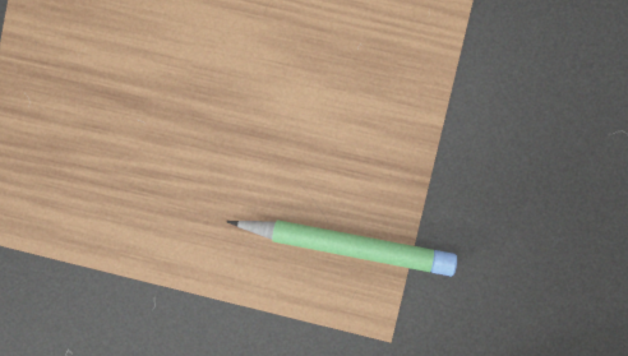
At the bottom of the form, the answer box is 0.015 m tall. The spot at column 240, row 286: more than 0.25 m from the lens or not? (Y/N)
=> Y
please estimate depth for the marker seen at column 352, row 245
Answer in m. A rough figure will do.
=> 0.3 m
